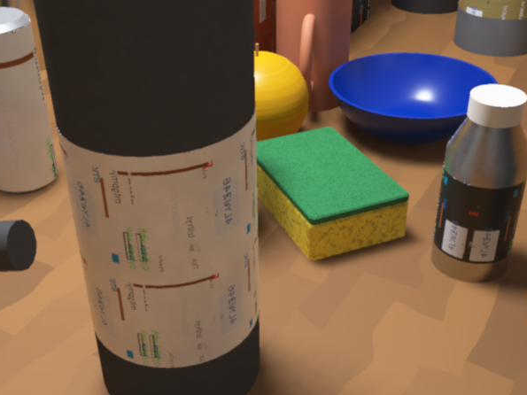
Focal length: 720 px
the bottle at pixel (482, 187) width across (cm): 4.6
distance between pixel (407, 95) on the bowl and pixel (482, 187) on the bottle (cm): 26.5
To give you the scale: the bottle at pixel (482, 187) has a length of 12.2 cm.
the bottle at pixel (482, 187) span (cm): 12.2
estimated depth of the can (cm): 51.8
